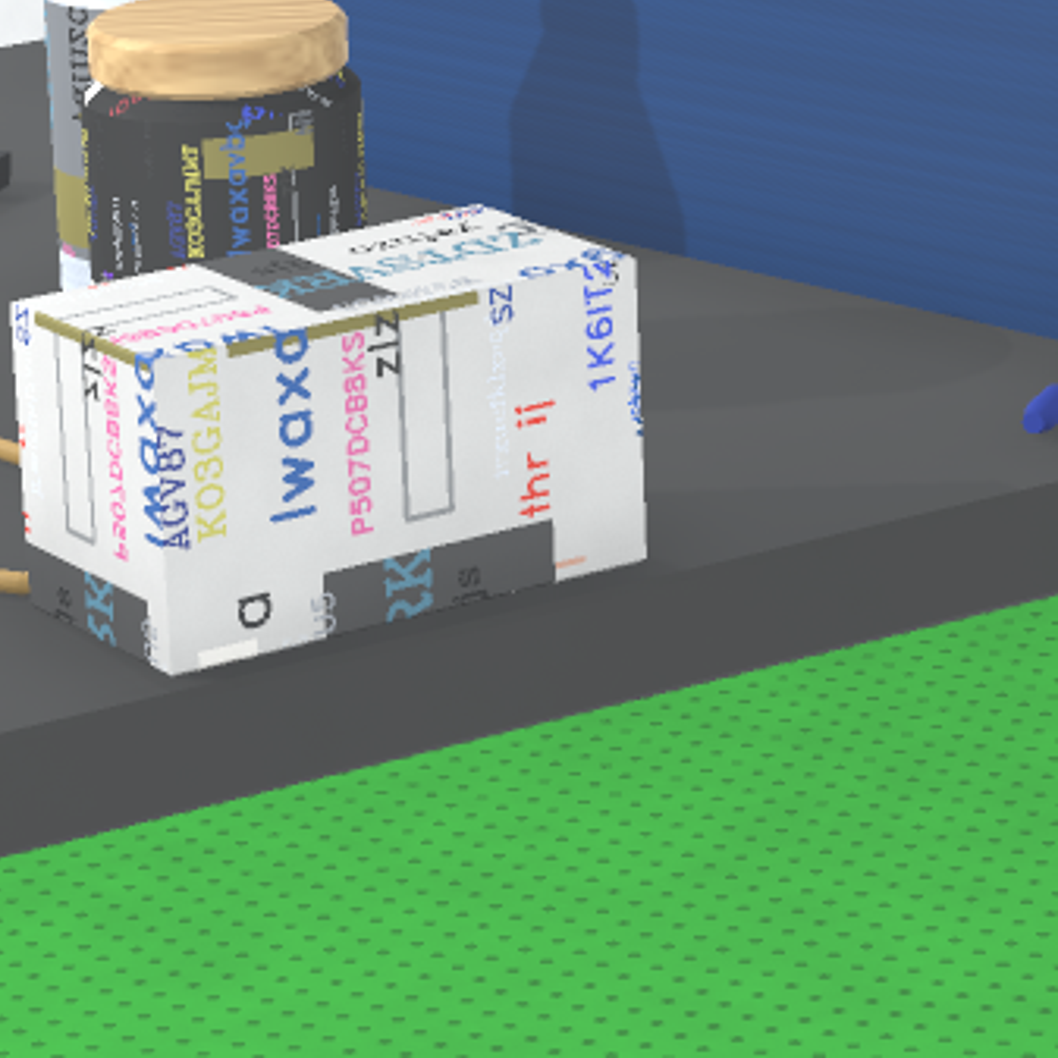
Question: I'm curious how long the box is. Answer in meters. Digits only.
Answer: 0.15

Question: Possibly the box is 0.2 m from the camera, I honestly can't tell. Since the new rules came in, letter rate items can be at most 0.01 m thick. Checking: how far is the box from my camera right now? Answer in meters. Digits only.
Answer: 1.38

